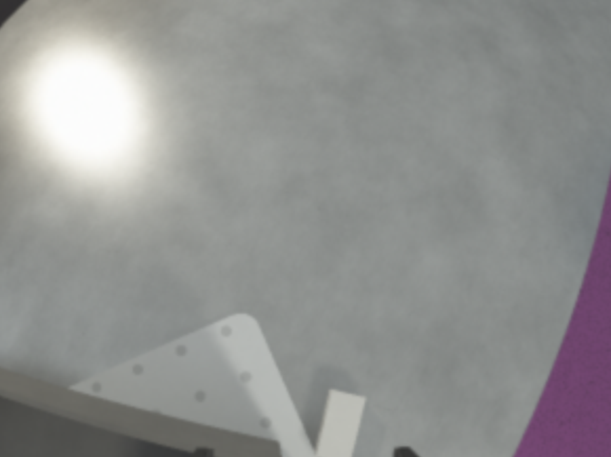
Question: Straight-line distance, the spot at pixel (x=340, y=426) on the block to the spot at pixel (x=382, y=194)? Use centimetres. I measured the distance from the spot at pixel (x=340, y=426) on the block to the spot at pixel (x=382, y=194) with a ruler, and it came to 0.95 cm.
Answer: I think there's been a mix-up: it looks like 16 cm, not 0.95 cm.

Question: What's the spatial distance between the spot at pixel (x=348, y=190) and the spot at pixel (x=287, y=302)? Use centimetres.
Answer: 9 cm

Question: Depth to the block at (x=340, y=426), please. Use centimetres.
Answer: 24.9 cm

